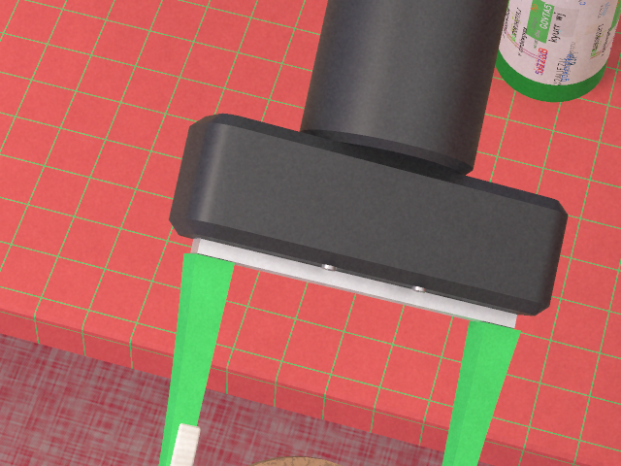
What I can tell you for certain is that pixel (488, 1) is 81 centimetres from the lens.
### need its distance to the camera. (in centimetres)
81 centimetres.

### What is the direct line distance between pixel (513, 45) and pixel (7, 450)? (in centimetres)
Approx. 111 centimetres.

